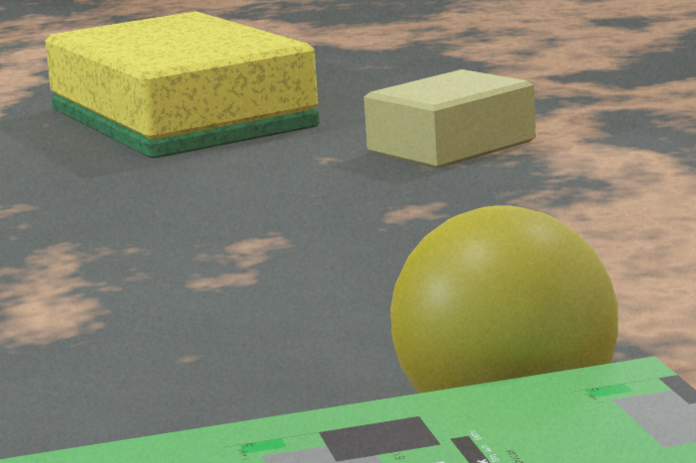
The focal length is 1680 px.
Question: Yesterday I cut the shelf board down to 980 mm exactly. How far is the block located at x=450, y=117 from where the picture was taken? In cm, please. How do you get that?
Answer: Real span ~ 5.4 cm
Opposite edges: (366, 139), (534, 97)
Span in the image = sqrt((534 - 366)**2 + (139 - 97)**2) = 173 px
Distance = focal length * real span / span in the image = 1680 * 5.4 / 173 = 52.4 cm
